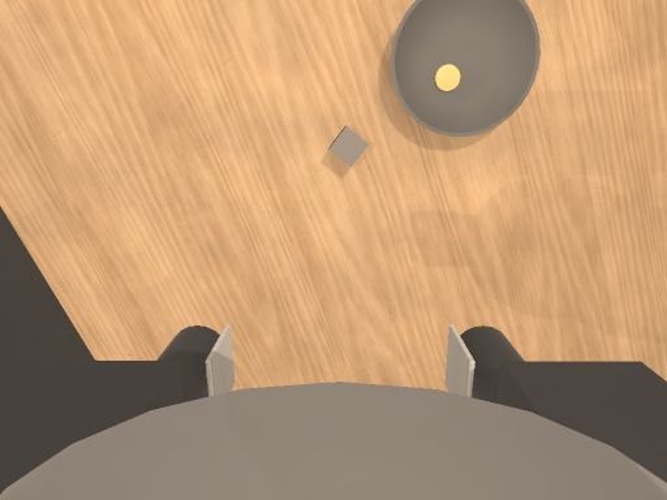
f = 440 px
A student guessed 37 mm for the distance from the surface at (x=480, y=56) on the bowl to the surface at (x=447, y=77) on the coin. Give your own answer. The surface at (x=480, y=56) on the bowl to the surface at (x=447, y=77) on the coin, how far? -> roughly 30 mm
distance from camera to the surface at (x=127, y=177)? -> The surface at (x=127, y=177) sits about 375 mm away.
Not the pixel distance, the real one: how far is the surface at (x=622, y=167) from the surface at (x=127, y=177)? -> That's roughly 426 mm.
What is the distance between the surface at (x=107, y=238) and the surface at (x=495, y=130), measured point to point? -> I'd say 351 mm.
